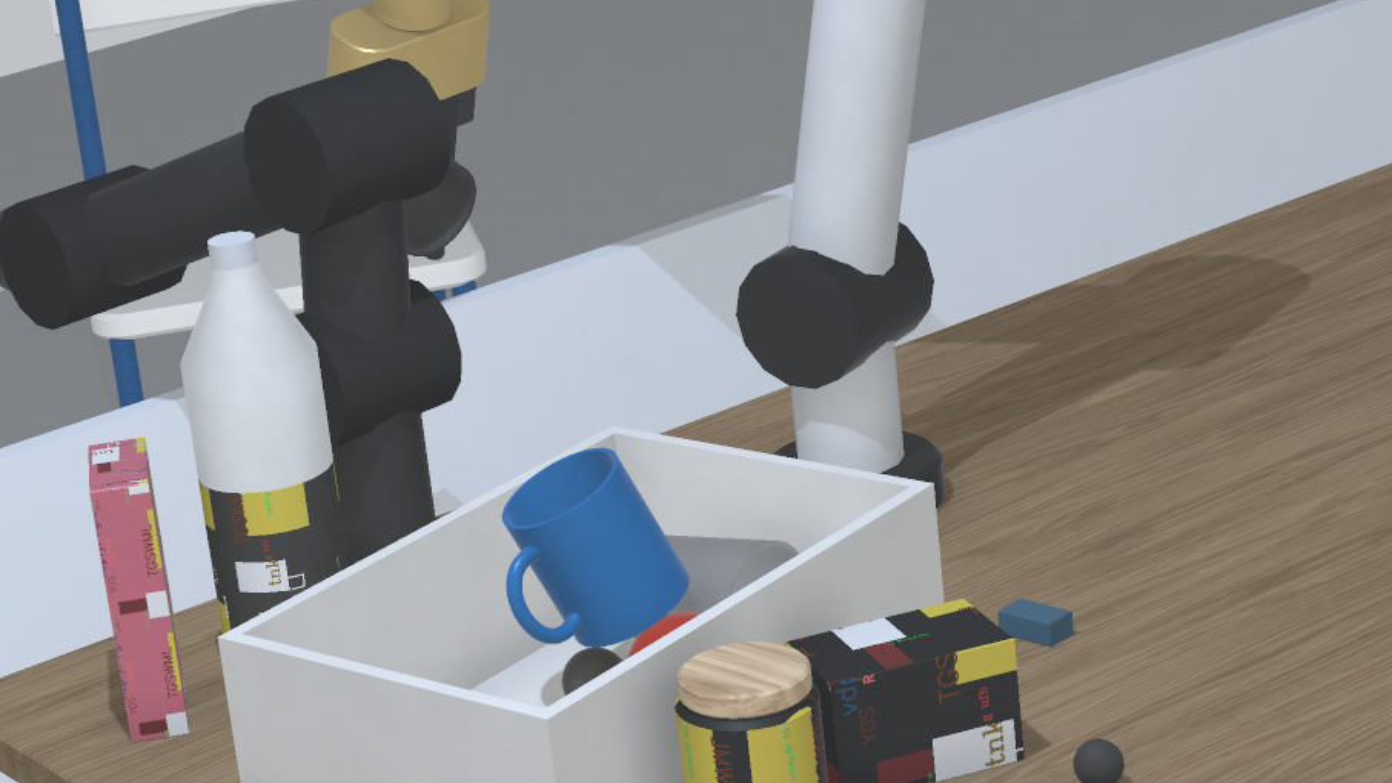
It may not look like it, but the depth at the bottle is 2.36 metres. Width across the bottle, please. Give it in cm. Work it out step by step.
Depth ≈ 236.0 cm (your figure)
Opposite edges: (193, 438), (326, 417)
Size in the image = sqrt((326 - 193)^2 + (438 - 417)^2) = 135 px
Focal length ≈ 3700 px
Actual size = depth * size in the image / focal length = 236.0 * 135 / 3700 = 8.6 cm
